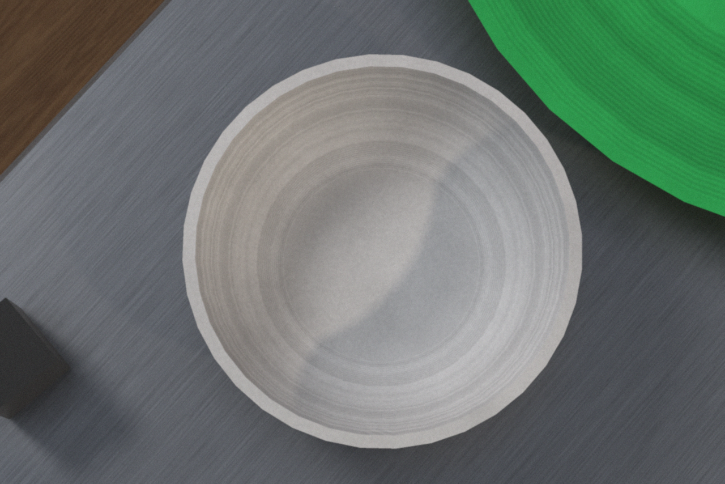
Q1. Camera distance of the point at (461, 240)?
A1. 0.438 m.

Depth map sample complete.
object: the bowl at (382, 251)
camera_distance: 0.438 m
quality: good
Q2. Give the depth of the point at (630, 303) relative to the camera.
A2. 0.44 m.

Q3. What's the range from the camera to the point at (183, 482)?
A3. 0.432 m.

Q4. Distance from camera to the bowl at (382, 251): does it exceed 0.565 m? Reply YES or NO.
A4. NO.

